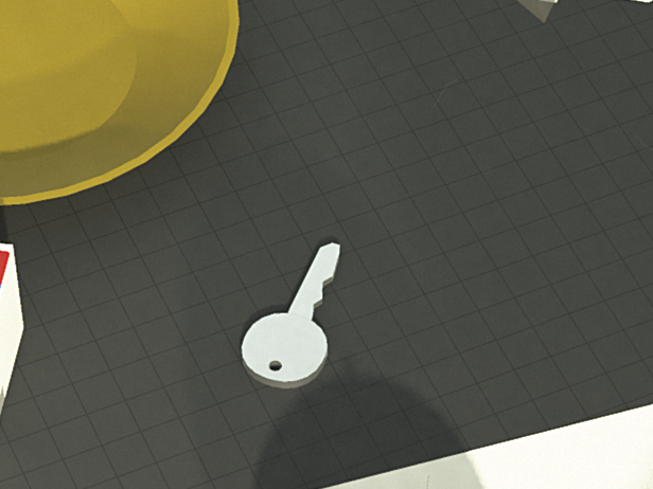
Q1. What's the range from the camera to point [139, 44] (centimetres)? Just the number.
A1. 97.6

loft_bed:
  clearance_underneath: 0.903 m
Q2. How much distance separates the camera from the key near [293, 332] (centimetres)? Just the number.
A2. 90.4

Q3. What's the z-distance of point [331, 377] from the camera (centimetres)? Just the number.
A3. 89.8

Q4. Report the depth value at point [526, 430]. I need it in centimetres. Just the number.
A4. 88.6

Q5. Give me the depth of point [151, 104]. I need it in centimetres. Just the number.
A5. 95.2

